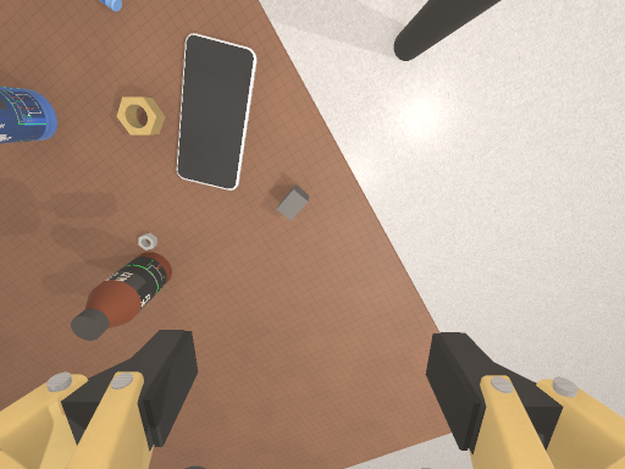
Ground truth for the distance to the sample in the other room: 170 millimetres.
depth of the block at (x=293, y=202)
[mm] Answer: 345 millimetres.
